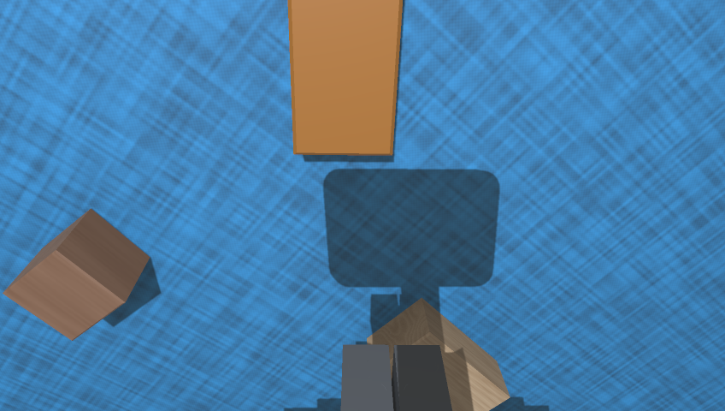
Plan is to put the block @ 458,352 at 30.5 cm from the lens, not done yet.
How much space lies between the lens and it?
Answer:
approximately 24.4 cm
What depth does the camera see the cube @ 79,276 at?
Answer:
approximately 19.9 cm
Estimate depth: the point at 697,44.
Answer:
approximately 19.9 cm
